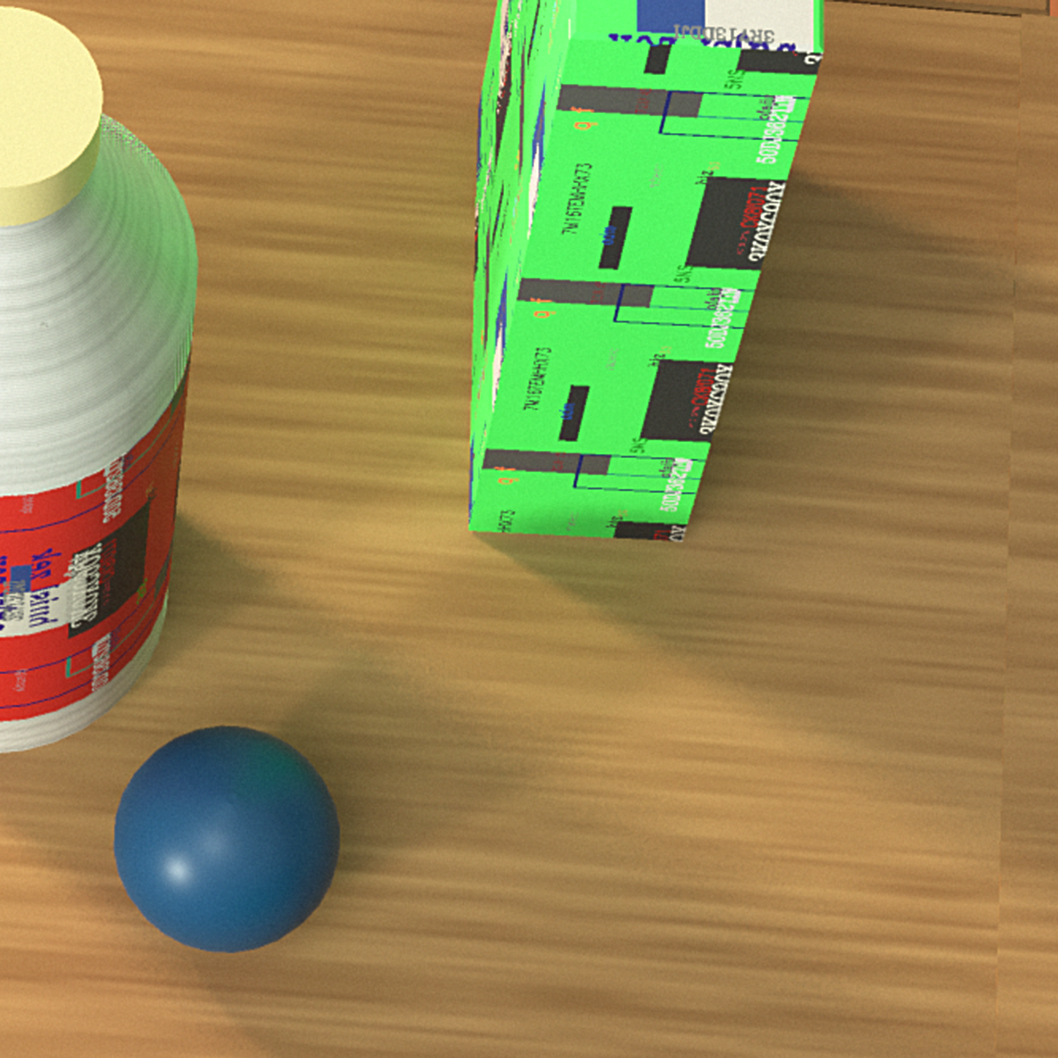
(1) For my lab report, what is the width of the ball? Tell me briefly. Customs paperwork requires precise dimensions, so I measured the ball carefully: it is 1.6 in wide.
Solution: 1.6 in
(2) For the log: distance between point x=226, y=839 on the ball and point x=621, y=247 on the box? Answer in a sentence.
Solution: I get 5.2 in.
